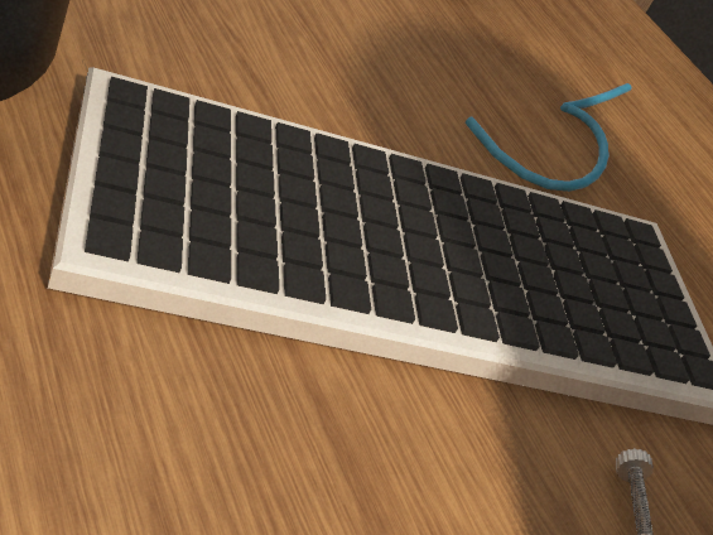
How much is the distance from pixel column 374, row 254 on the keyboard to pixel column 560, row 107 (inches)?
9.9 inches
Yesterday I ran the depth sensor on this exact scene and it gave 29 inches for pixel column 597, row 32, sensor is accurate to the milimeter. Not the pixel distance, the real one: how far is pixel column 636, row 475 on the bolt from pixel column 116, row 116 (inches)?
9.9 inches
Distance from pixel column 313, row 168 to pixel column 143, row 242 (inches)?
4 inches
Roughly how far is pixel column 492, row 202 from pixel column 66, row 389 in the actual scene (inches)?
9.1 inches
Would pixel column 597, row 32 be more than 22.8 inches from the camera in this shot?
yep
